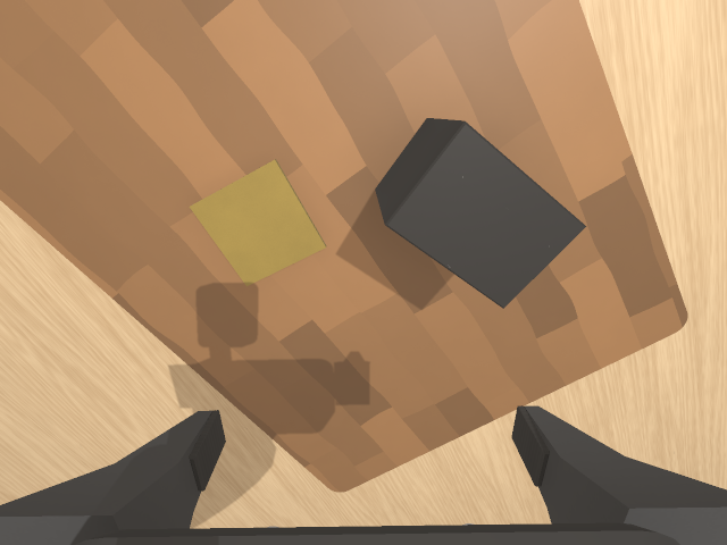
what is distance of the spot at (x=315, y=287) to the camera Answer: 28cm
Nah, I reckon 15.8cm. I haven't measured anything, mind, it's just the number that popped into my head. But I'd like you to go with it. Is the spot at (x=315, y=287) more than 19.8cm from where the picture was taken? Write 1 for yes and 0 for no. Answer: 1
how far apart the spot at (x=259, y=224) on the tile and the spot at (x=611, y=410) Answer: 36.9cm
